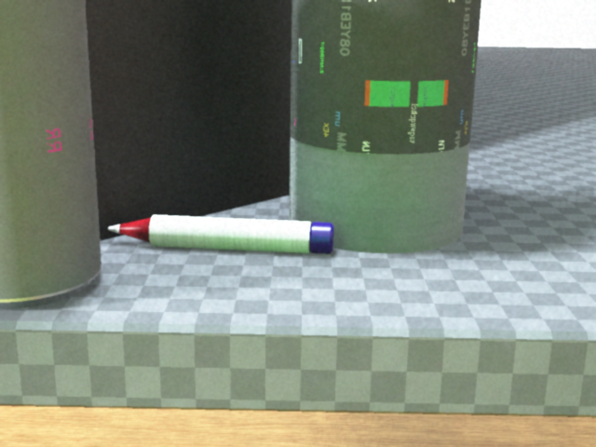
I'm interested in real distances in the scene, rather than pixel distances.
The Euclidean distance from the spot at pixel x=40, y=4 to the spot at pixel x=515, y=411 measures 19.1 centimetres.
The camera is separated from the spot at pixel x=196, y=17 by 32.7 centimetres.
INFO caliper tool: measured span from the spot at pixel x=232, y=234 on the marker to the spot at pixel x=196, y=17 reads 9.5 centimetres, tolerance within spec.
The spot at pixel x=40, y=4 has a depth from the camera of 22.6 centimetres.
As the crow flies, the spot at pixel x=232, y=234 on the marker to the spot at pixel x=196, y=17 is 9.5 centimetres.
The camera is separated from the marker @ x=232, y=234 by 30.2 centimetres.
